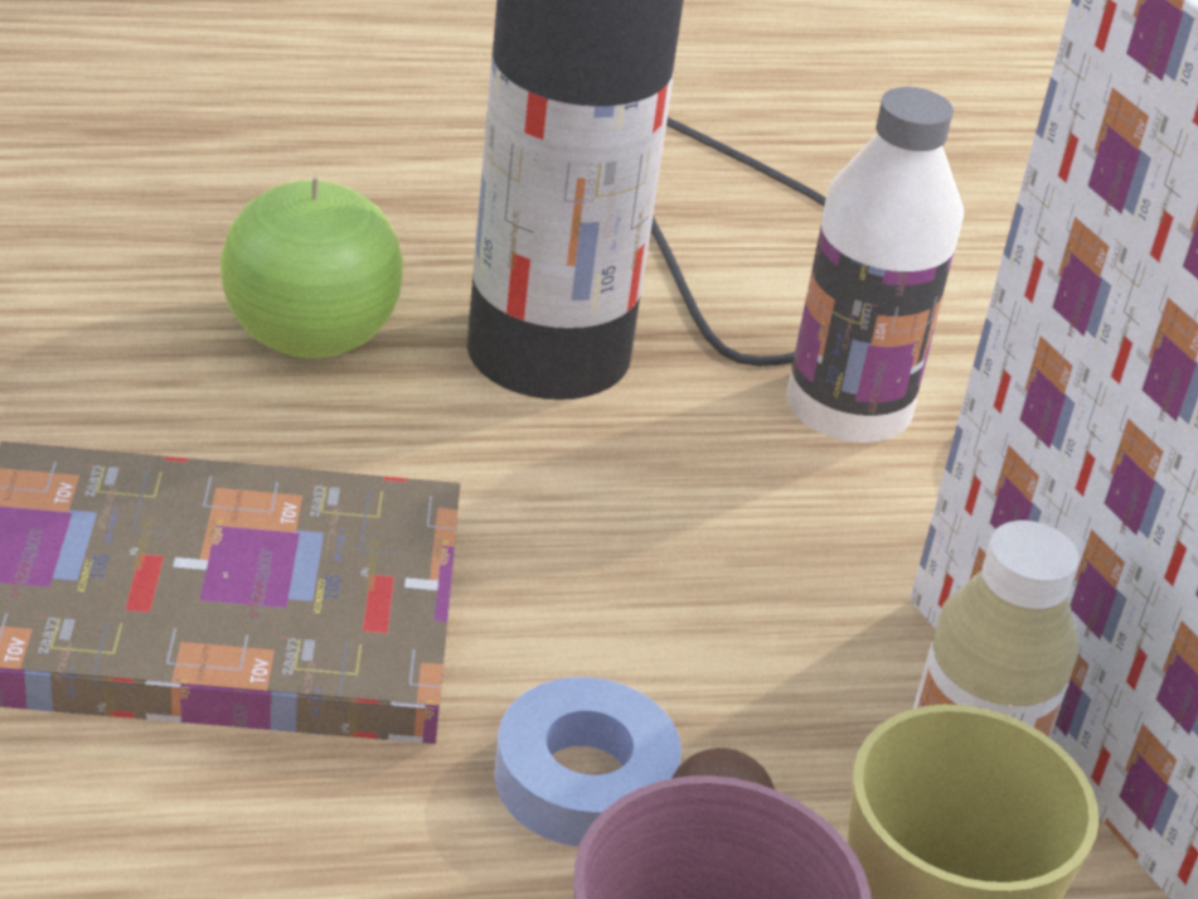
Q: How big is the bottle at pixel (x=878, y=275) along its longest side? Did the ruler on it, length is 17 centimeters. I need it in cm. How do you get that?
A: Actual size ≈ 17.0 cm (given)
There's nothing to calculate: the length is 17.0 cm.
